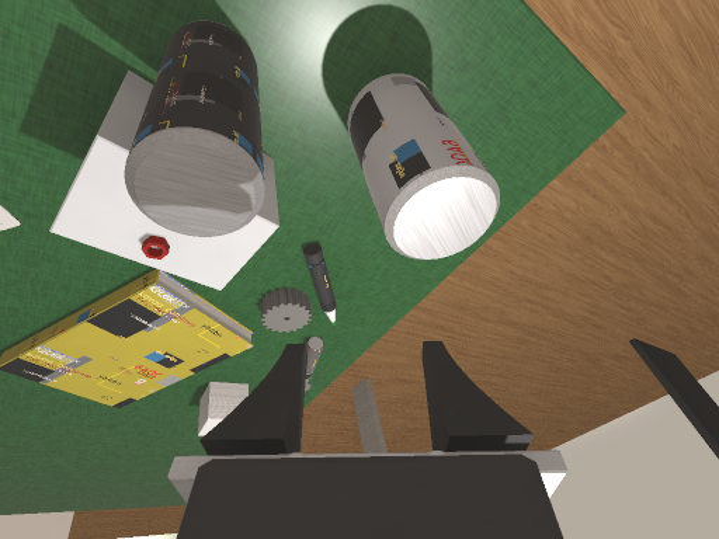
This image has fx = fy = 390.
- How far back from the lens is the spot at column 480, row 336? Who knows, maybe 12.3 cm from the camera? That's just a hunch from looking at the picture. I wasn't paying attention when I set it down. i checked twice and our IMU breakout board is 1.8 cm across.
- Maybe 214.2 cm.
